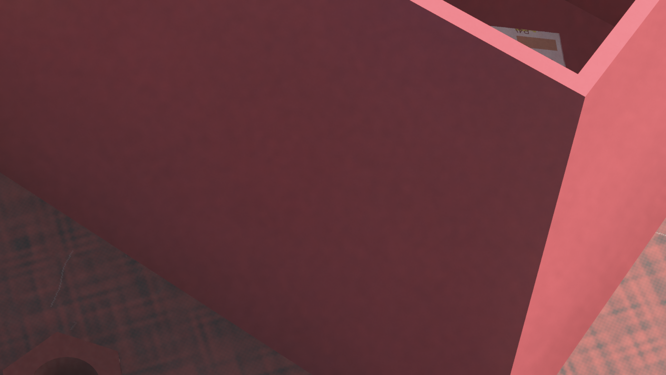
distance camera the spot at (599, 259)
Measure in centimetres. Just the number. 49.7
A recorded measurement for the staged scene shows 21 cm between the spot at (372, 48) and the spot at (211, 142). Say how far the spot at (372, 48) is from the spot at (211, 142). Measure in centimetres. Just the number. 21
